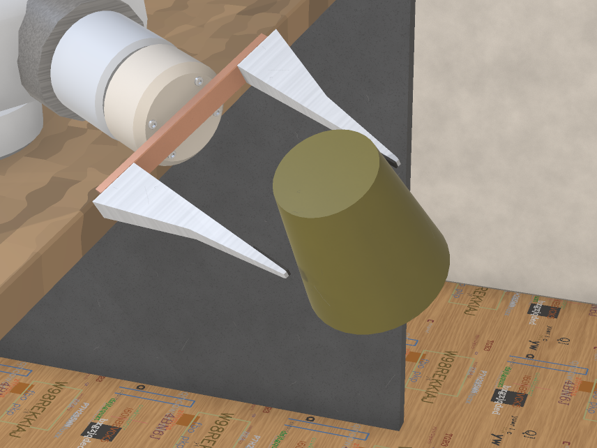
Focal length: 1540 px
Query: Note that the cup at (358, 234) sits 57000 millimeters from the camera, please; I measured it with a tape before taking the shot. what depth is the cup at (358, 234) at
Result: Roughly 693 millimeters. The 57000 millimeters figure must have the wrong number or unit.
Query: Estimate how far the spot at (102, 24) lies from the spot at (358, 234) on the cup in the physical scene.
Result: Around 230 millimeters.
